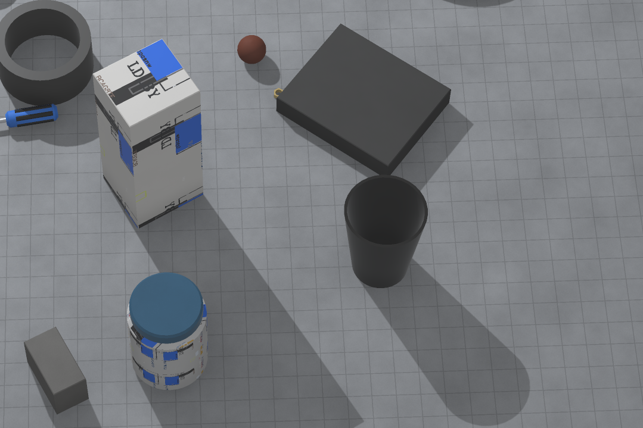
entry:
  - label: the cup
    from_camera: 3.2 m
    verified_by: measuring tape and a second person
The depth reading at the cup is 3.2 m.
